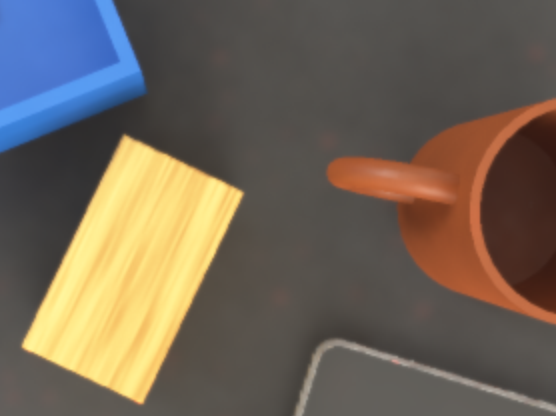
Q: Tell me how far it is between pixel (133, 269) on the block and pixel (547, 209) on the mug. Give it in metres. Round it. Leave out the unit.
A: 0.17
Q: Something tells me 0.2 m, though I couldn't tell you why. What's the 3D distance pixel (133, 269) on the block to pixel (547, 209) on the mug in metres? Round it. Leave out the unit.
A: 0.17
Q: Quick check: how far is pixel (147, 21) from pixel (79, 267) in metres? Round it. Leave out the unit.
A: 0.11
